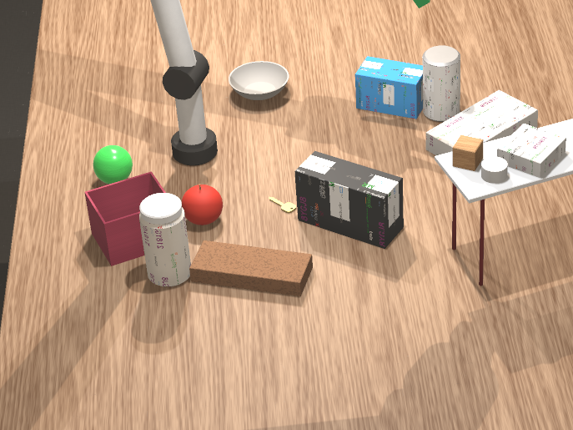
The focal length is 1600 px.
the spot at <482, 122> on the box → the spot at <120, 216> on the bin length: 2.1 feet
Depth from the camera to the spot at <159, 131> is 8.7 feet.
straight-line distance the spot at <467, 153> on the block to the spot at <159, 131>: 2.1 feet
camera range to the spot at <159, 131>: 8.7 feet
